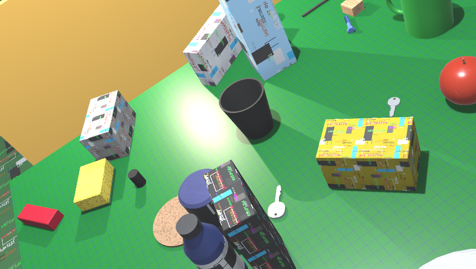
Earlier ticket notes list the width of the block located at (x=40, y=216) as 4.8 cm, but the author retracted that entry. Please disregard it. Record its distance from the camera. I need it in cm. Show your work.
Actual size ≈ 3.7 cm
Edges: (38, 226), (42, 207)
Size in pixels = √((42 - 38)² + (226 - 207)²) = 19 px
Focal length ≈ 500 px
Depth = focal length × actual size / size in pixels = 500 × 3.7 / 19 = 97.4 cm
